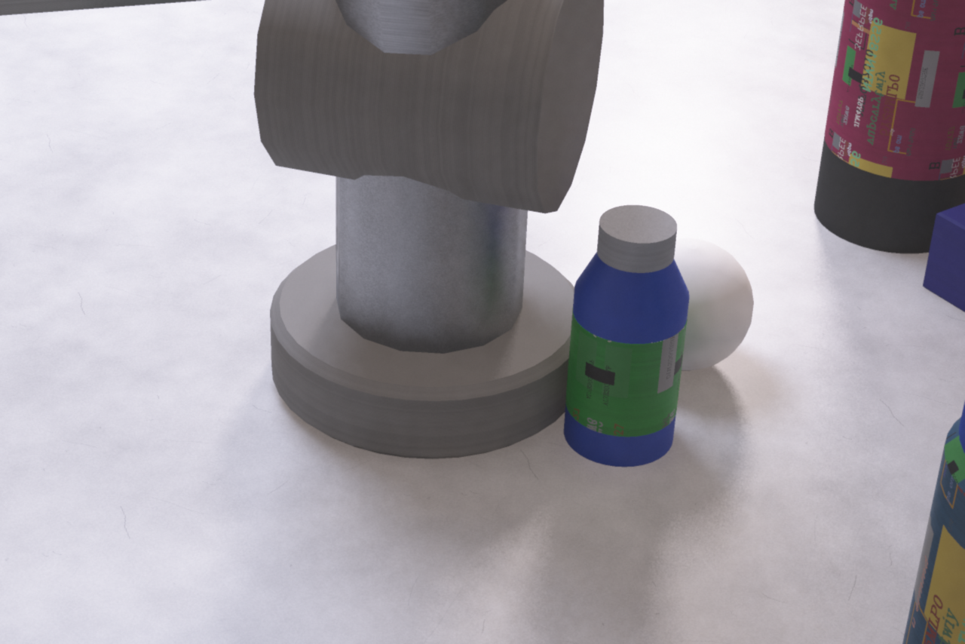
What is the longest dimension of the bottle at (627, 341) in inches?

4.2 in

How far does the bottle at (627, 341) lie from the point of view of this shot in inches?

28.2 in

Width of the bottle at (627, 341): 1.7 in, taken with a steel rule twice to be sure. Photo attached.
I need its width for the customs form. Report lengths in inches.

1.7 in

